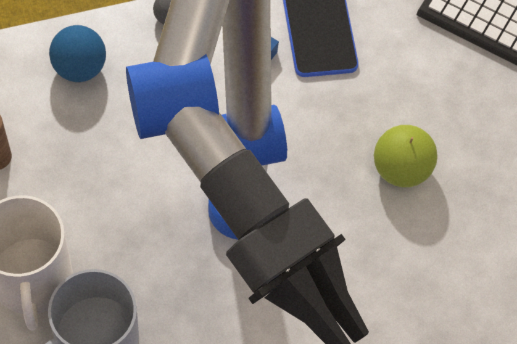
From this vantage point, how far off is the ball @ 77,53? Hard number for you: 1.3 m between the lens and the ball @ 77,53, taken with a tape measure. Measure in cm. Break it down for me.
Depth = 130.0 cm (from the question)
No estimate is needed, so the answer is 130.0 cm.
